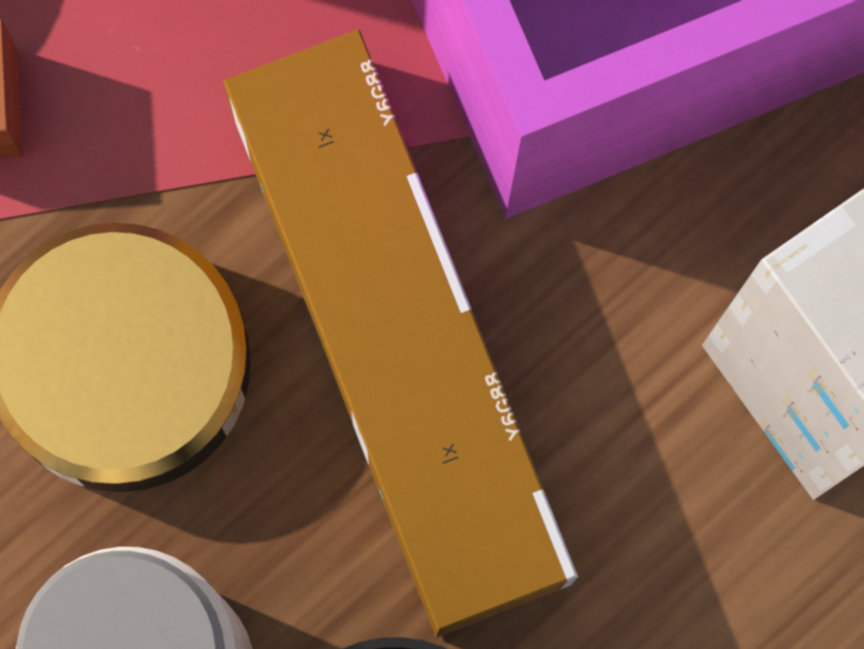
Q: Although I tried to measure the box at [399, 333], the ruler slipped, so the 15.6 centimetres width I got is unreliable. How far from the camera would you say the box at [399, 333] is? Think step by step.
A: True size: about 4.8 cm
Edges: (328, 359), (469, 304)
Size in pixels = sqrt((469 - 328)^2 + (359 - 304)^2) = 151 px
Focal length: about 2770 px
Distance from the camera = focal length * true size / size in pixels = 2770 * 4.8 / 151 = 88.1 cm
